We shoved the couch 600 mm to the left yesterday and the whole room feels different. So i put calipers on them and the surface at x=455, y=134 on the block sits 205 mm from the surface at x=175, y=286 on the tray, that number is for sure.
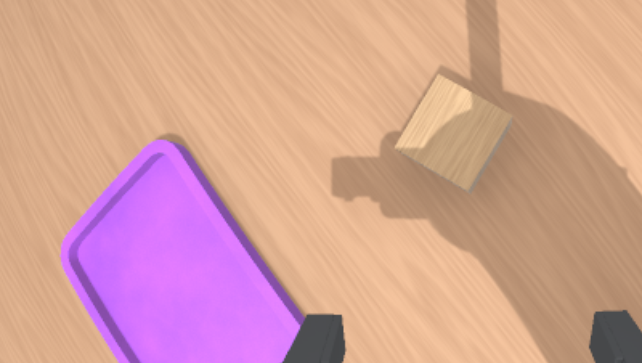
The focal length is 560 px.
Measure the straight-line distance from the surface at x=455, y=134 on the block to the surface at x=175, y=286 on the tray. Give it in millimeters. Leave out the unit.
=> 205
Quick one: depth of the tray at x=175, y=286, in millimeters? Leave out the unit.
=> 358
